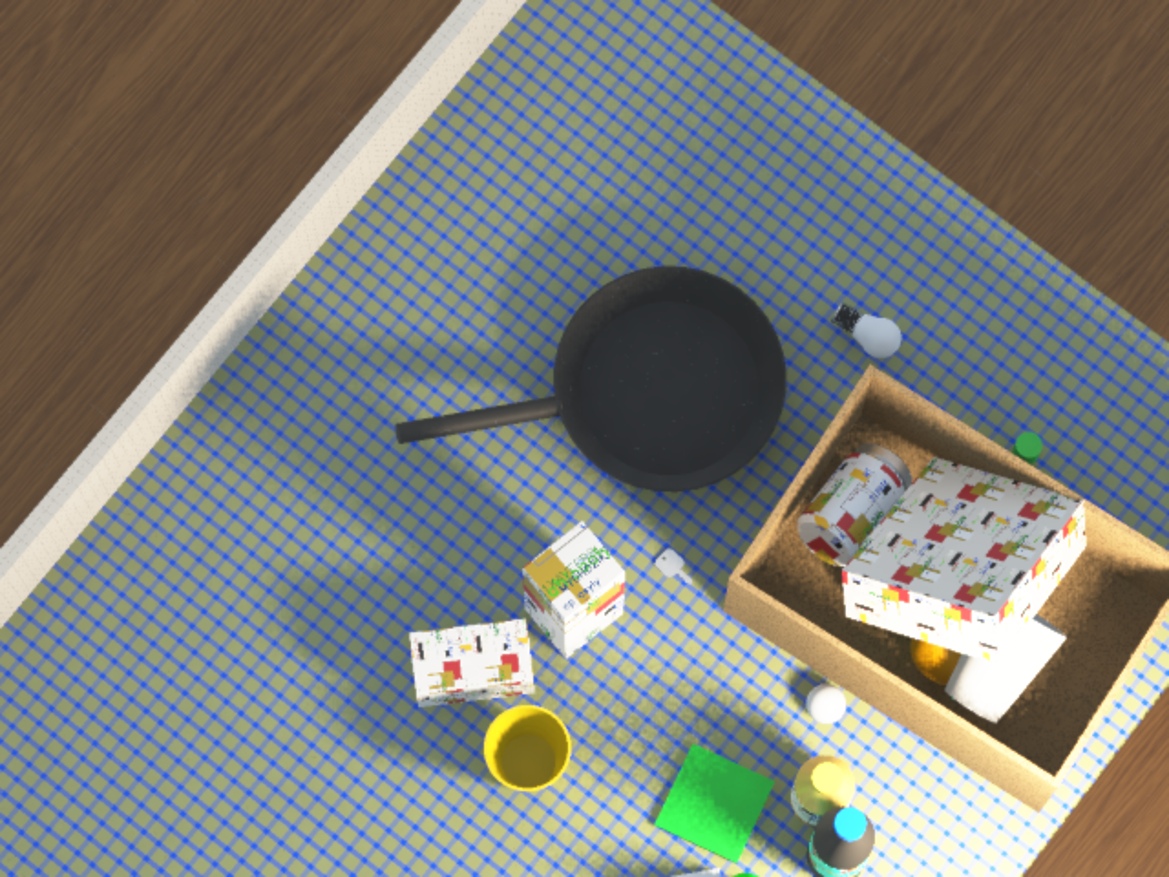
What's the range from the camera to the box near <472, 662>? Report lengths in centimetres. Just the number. 415
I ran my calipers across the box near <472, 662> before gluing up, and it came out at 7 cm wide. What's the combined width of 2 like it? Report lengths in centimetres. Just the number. 14
